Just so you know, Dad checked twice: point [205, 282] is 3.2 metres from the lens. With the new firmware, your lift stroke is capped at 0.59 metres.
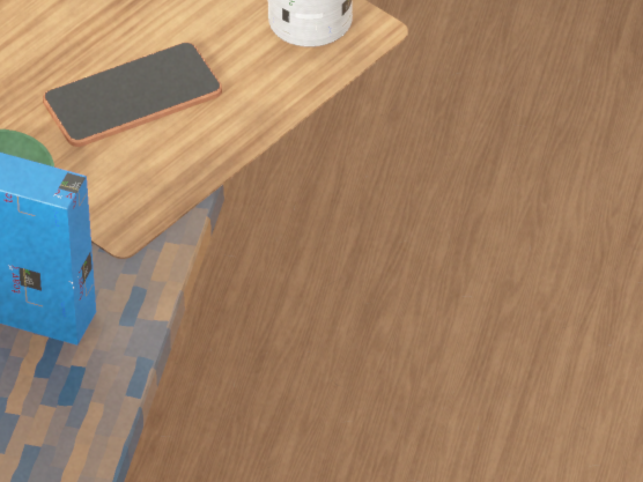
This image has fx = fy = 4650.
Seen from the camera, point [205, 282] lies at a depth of 3.2 metres.
